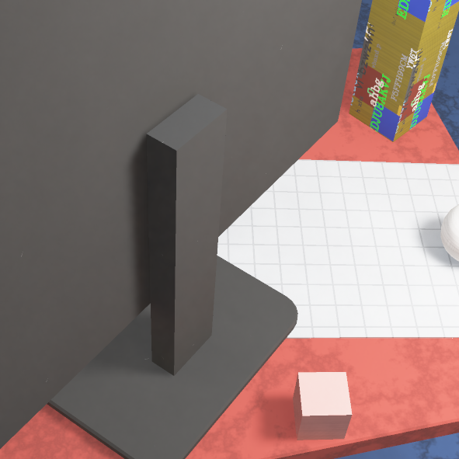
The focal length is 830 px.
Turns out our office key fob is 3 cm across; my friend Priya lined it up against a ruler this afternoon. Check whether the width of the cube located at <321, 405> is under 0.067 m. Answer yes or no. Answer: yes
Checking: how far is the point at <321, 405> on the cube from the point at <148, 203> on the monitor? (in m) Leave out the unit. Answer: 0.235
